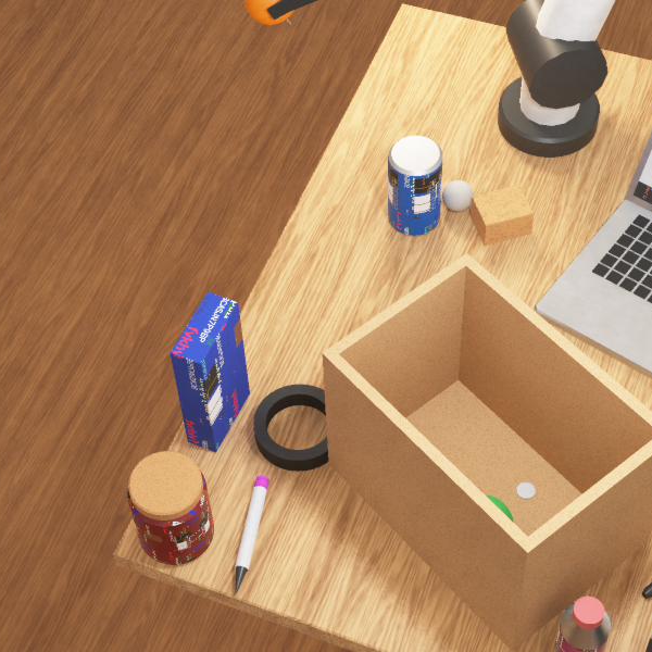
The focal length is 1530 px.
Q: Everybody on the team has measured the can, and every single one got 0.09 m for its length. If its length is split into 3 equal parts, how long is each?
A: 0.03 m
